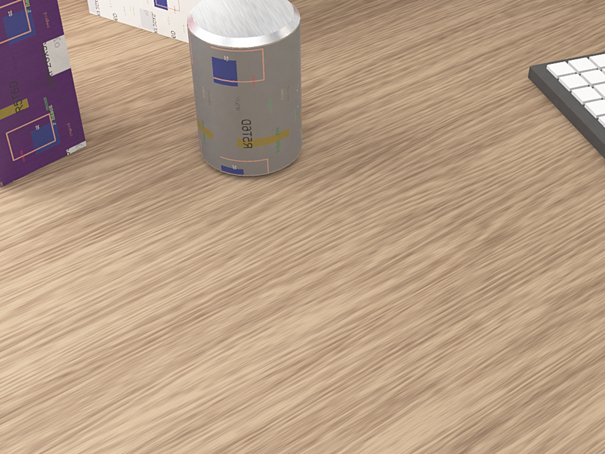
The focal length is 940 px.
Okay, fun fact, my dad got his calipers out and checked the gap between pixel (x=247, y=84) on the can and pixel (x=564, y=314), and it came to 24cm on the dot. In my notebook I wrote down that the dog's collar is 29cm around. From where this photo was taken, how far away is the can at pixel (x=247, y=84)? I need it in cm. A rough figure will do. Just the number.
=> 59
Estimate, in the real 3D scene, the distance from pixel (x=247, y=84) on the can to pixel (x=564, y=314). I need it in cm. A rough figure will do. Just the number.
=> 24
